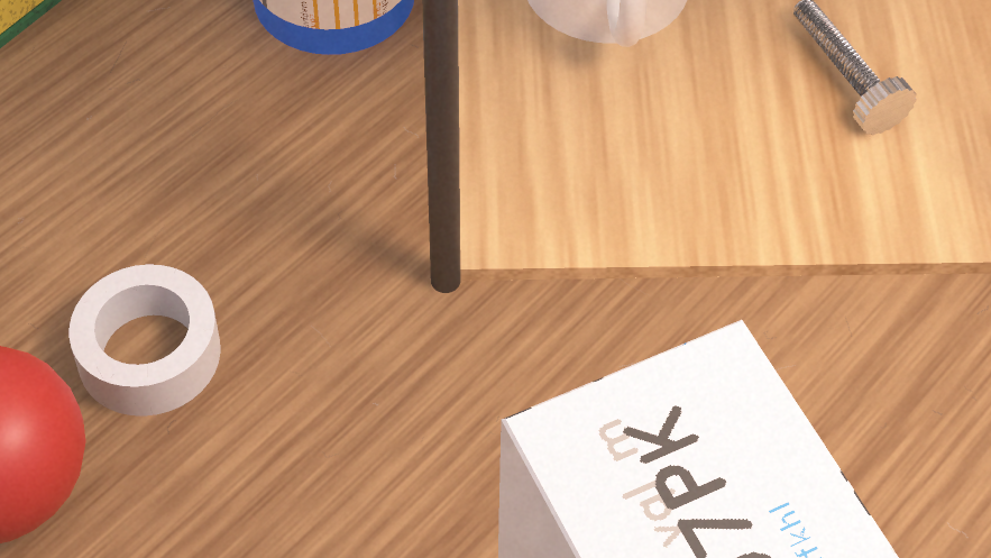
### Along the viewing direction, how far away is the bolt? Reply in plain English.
Along the camera's viewing axis, the bolt is 69.7cm out.

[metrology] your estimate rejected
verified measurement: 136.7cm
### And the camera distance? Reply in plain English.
Measured from the camera, the bolt is 136.7cm away.

